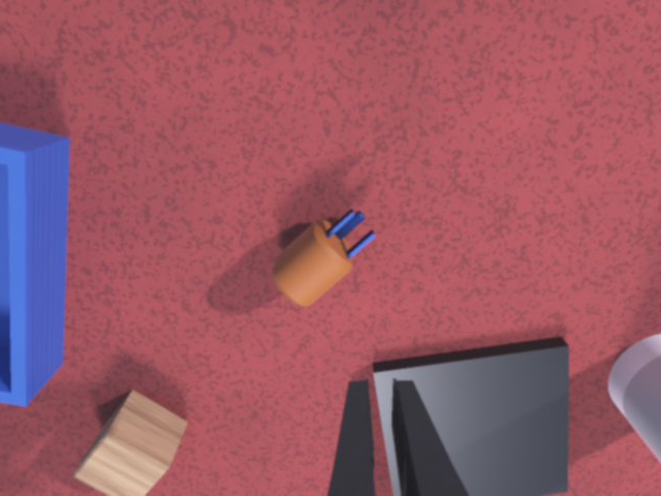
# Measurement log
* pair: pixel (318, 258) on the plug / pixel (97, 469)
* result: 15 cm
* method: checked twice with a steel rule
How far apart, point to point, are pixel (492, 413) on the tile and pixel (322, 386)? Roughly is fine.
9 cm
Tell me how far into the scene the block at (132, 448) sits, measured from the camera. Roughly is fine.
23 cm
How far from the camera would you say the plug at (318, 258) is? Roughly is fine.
20 cm
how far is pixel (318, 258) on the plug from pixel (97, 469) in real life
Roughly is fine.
15 cm
